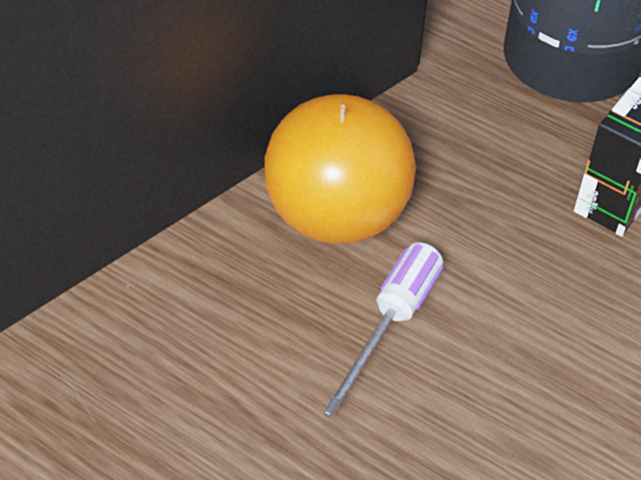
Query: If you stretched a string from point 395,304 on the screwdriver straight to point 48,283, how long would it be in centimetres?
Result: 18 cm.
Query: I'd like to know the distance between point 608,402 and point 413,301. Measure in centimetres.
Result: 11 cm.
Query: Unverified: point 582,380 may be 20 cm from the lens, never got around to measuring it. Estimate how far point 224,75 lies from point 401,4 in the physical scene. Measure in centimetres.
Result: 13 cm.
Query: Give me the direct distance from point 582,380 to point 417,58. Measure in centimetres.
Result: 24 cm.
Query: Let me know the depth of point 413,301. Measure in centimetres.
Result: 63 cm.
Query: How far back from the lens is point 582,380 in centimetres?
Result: 62 cm.
